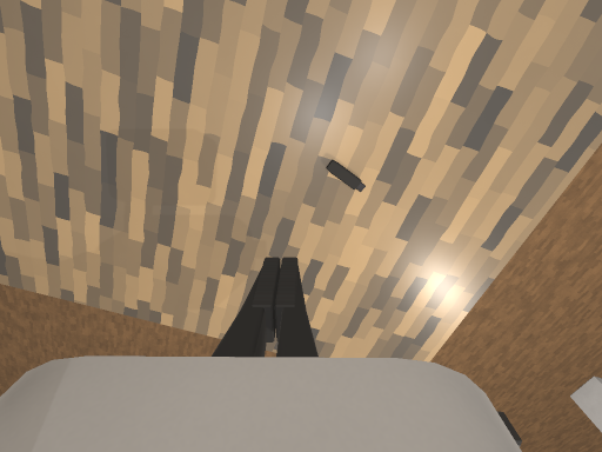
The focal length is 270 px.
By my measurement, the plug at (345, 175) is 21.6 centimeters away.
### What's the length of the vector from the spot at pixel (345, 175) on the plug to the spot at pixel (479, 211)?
approximately 12.2 centimeters

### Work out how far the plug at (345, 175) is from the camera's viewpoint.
21.6 centimeters

